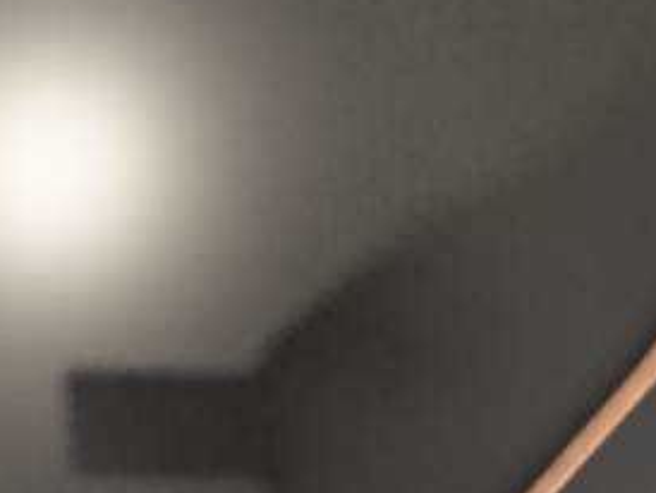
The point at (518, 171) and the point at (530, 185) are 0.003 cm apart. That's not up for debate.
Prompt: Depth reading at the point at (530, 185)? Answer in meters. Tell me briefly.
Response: Maybe 0.128 metres.

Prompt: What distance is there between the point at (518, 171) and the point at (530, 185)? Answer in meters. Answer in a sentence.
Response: Roughly 0.003 metres. The 0.003 cm figure must have the wrong number or unit.

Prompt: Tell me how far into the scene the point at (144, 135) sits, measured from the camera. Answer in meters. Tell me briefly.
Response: Roughly 0.121 metres from the viewpoint.

